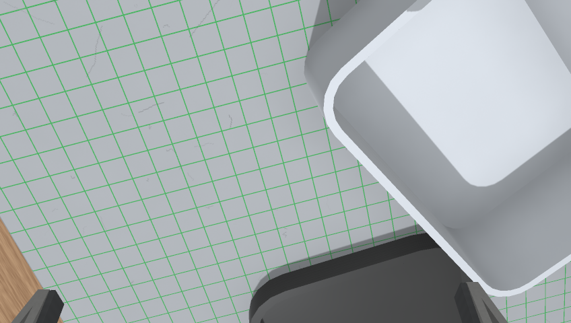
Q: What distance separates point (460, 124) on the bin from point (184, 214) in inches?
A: 7.5 in
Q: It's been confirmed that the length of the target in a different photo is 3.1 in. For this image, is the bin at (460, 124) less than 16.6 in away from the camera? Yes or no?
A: yes
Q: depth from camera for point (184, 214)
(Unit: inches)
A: 12.3 in
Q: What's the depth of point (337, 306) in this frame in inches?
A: 14 in
